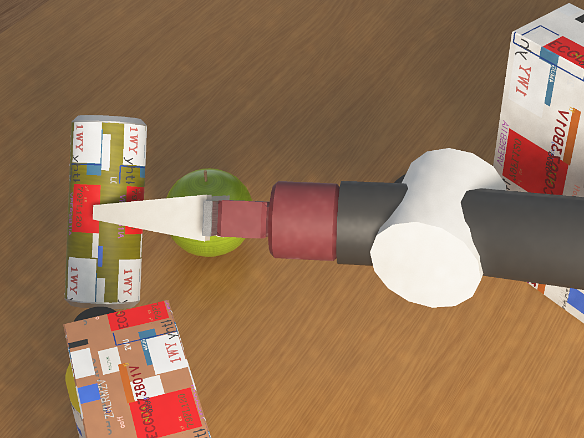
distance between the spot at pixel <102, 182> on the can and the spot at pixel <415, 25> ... 56.2 cm
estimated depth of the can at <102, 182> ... 72.1 cm
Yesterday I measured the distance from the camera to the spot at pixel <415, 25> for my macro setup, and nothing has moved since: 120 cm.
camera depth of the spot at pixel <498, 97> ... 109.3 cm
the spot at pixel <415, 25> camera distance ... 120 cm
